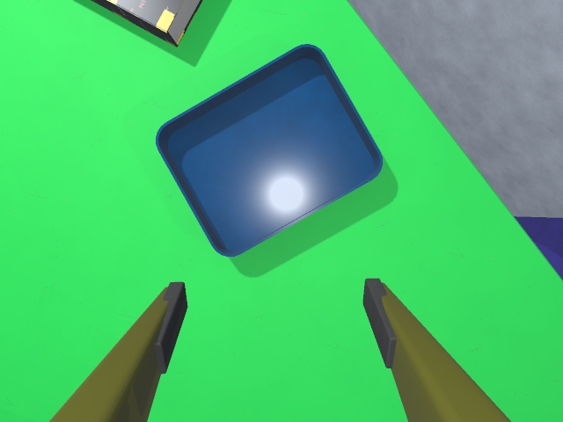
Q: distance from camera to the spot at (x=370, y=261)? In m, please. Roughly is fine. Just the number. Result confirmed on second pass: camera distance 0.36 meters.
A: 0.36
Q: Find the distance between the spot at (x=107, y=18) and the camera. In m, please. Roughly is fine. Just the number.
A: 0.37
